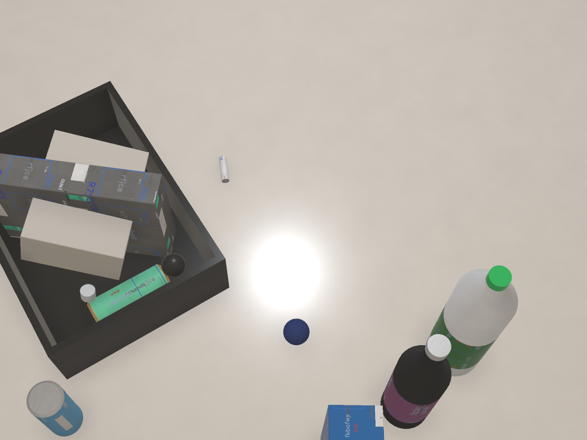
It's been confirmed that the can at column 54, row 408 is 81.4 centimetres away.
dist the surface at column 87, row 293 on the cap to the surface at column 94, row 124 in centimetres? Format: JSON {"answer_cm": 24.7}
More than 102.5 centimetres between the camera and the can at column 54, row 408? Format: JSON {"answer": false}
